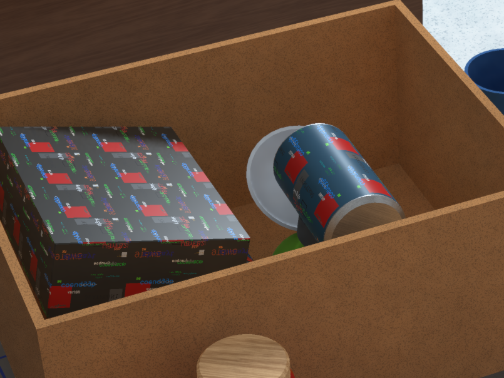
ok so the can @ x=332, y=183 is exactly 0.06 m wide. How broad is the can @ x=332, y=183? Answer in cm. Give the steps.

Actual size: about 6.0 cm (as stated)
There's nothing to calculate: the width is 6.0 cm.
